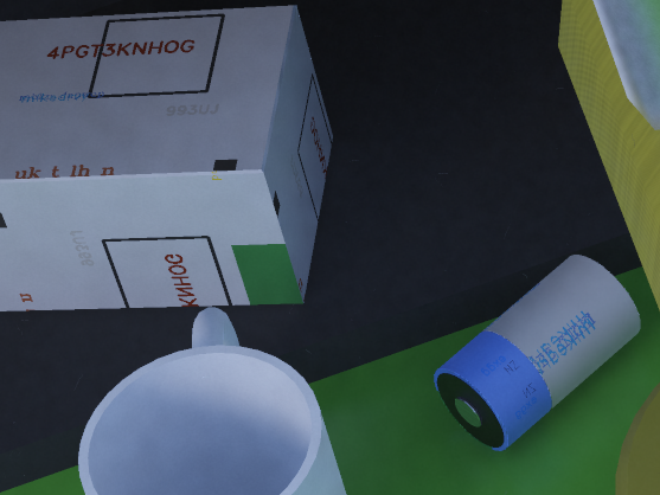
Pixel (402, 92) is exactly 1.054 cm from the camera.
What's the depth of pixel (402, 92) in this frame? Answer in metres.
That 1.054 cm doesn't fit this picture. I'd estimate 1.054 m.

